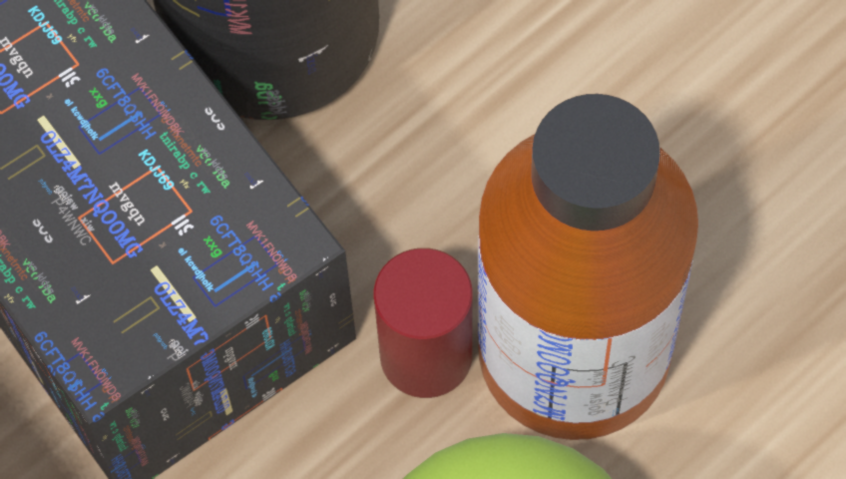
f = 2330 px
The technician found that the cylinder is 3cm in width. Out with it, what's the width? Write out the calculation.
Physical size ≈ 3.0 cm (your figure)
So the width is 3.0 cm.
